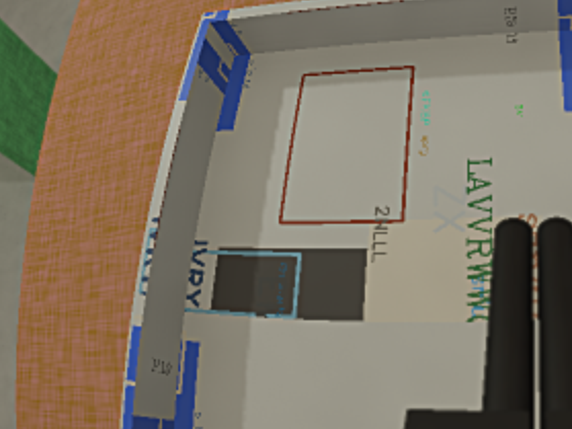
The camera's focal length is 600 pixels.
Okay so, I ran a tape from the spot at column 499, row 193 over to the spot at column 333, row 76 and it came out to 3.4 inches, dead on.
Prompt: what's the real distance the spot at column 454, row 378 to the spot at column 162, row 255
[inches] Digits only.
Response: 4.4

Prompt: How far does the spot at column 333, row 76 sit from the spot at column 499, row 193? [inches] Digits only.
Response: 3.4

